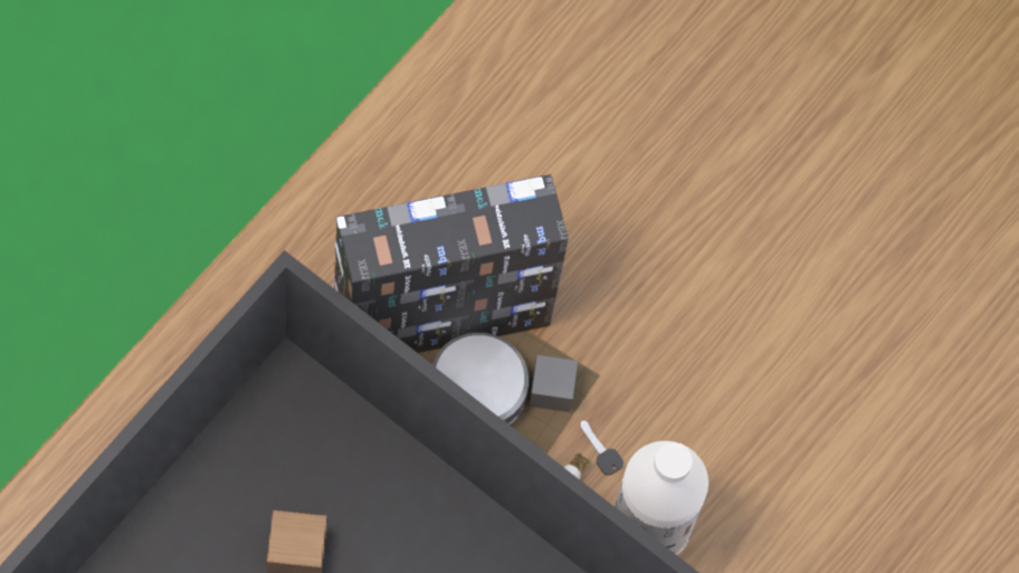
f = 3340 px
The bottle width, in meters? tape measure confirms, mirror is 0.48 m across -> 0.07 m
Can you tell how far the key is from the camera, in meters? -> 2.89 m
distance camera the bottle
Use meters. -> 2.72 m
